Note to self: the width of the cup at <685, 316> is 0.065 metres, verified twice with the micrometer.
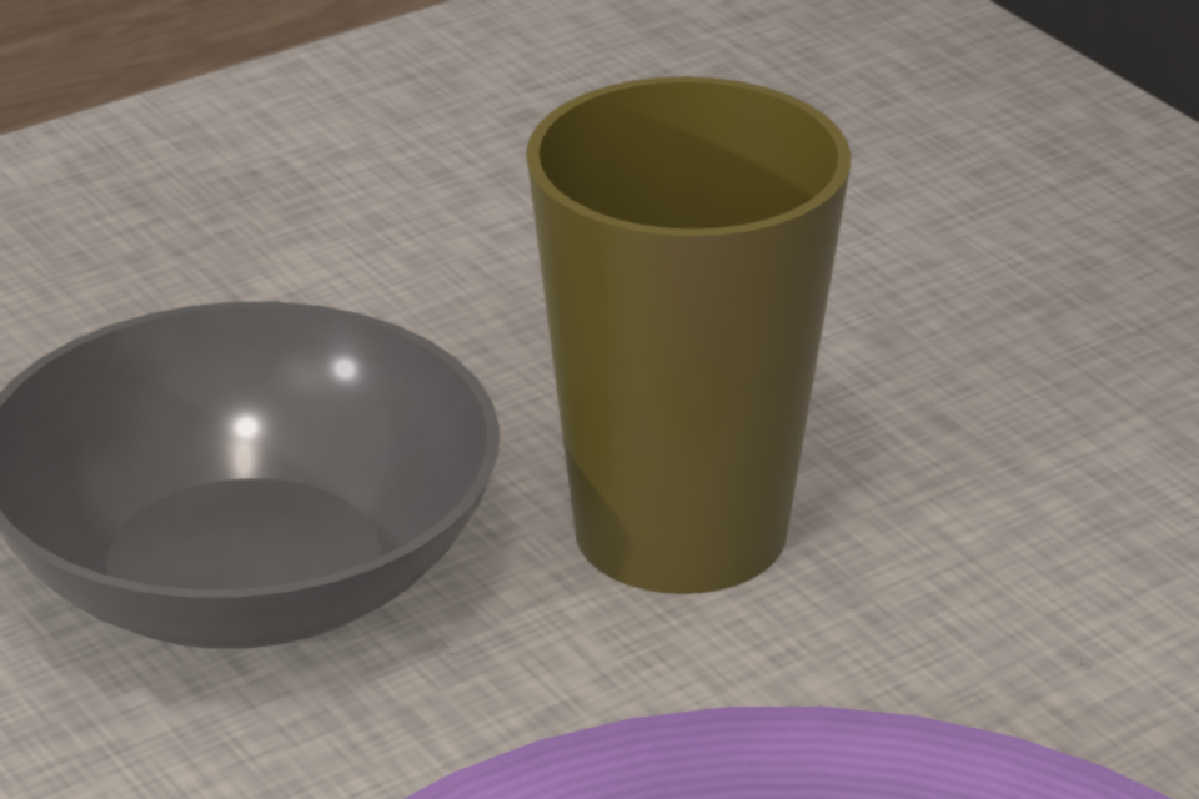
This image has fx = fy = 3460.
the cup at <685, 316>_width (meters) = 0.065
